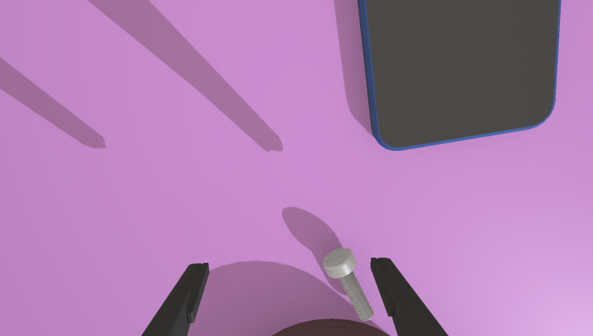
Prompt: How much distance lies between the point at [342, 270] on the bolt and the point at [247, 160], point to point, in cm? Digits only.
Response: 6.6

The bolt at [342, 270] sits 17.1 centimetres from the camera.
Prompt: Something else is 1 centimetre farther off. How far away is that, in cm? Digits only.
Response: 18.1

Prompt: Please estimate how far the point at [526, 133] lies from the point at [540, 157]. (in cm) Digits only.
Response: 1.4

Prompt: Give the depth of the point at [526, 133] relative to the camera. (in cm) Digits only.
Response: 16.6

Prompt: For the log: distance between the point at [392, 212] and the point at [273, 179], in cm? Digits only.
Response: 5.8

